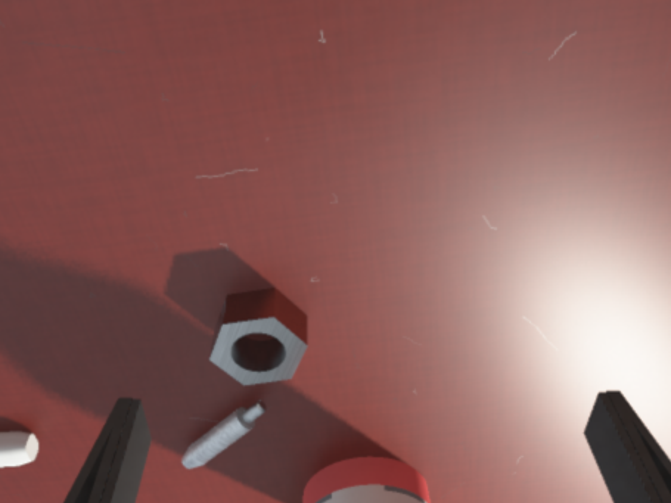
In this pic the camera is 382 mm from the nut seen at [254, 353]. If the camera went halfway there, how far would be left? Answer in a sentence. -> Going by the figure you gave, it's 191 mm.
